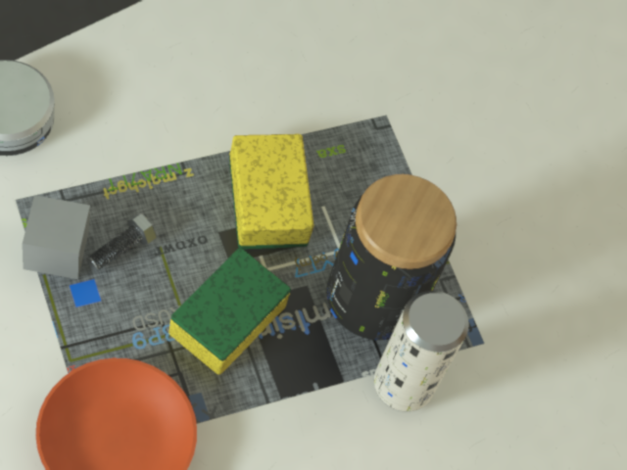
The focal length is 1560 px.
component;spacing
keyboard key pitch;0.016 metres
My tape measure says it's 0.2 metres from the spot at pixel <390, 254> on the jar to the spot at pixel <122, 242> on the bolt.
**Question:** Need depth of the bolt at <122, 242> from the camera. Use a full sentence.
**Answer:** The depth of the bolt at <122, 242> is 1.06 metres.

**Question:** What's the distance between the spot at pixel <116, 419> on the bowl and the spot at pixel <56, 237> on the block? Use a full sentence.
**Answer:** The spot at pixel <116, 419> on the bowl and the spot at pixel <56, 237> on the block are 0.13 metres apart.

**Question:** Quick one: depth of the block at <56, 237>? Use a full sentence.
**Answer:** The camera depth at the block at <56, 237> is 1.02 metres.

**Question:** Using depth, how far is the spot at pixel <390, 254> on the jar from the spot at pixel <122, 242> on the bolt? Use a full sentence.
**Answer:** The Euclidean distance from the spot at pixel <390, 254> on the jar to the spot at pixel <122, 242> on the bolt measures 0.2 metres.

